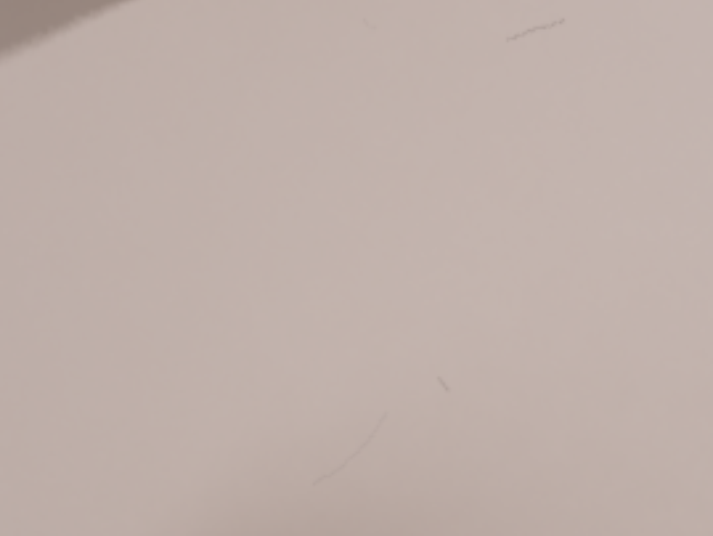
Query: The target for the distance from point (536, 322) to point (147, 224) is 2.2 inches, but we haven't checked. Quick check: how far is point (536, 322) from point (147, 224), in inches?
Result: 2 inches
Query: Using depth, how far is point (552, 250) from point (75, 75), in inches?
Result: 2.5 inches
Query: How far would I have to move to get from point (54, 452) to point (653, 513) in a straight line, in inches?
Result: 3 inches
